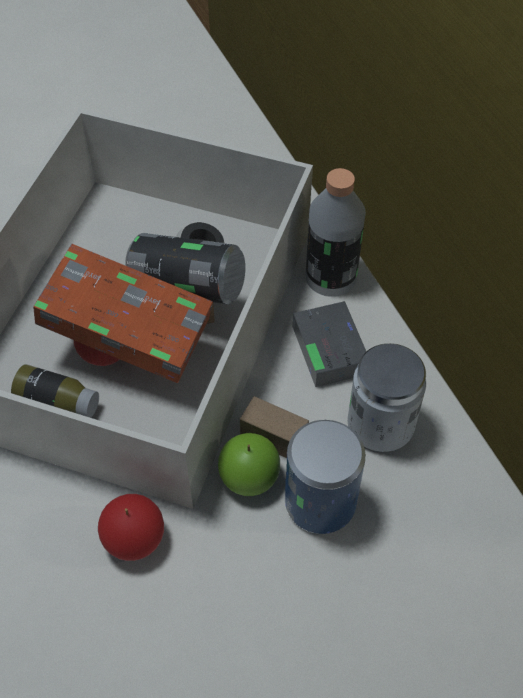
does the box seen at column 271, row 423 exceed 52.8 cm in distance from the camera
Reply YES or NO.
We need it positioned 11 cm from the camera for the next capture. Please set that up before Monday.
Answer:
YES
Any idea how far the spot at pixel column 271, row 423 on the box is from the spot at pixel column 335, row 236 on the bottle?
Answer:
Just about 22.3 cm.
